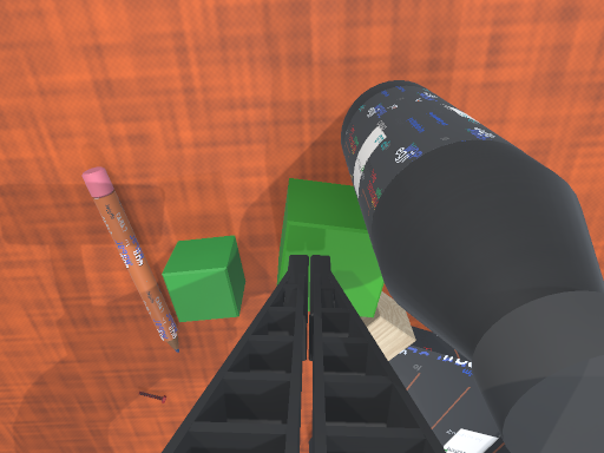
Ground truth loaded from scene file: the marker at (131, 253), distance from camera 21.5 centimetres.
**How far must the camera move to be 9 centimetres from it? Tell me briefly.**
Going by the figure you gave, it's 12.5 centimetres.

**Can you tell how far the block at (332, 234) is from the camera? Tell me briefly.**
Measured from the camera, the block at (332, 234) is 16.6 centimetres away.

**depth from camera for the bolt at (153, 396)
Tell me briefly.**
The bolt at (153, 396) is at a depth of 28.7 centimetres.

